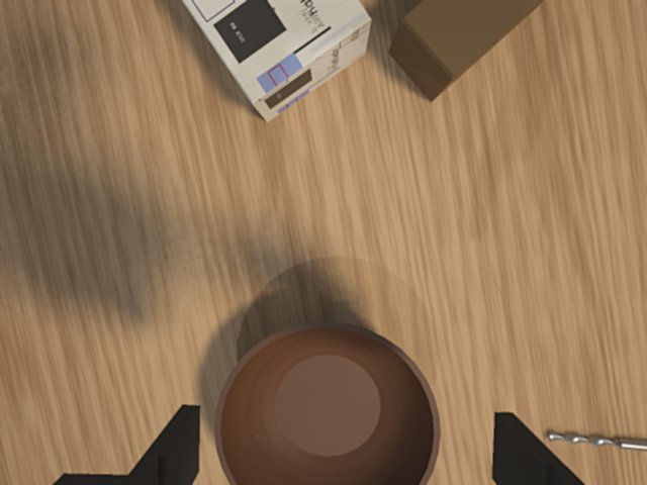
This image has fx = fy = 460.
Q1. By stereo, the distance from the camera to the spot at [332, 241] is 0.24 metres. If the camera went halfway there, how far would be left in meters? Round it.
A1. 0.12 metres.

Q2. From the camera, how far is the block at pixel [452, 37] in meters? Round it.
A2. 0.19 metres.

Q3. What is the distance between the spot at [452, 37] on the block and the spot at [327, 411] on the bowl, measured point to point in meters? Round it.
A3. 0.19 metres.

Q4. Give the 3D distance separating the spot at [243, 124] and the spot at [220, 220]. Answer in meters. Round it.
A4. 0.05 metres.

